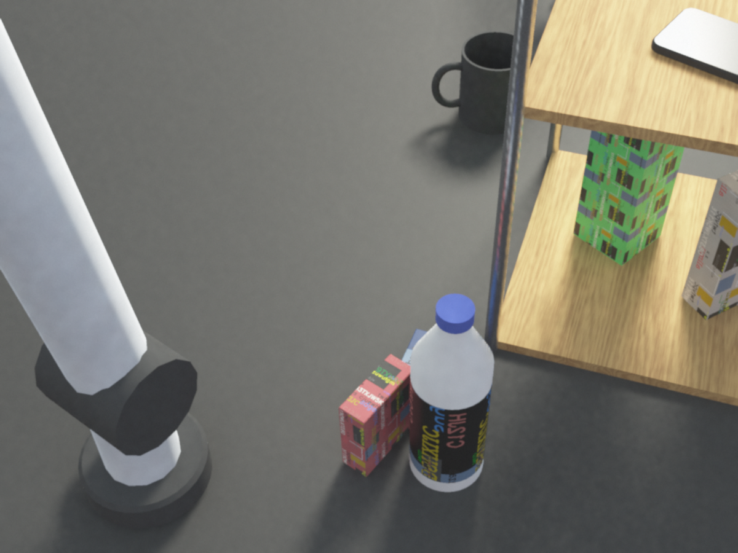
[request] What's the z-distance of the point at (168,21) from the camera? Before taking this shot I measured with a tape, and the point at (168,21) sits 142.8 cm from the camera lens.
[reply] 142.8 cm
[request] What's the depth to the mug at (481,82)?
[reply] 118.6 cm
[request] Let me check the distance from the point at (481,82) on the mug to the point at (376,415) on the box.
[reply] 49.8 cm
